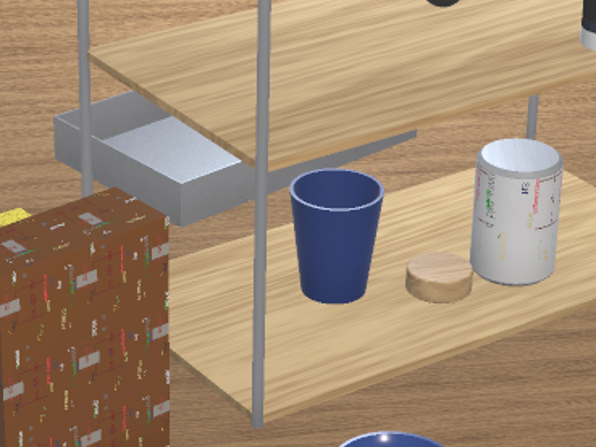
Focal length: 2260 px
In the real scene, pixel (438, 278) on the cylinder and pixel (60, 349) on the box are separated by 1.4 feet, point to point.
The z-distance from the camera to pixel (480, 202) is 6.4 feet.
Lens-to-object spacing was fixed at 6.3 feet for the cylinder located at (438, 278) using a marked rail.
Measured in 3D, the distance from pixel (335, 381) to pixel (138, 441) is 0.6 feet.
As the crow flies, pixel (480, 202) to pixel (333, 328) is 0.6 feet.
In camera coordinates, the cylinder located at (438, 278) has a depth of 6.3 feet.
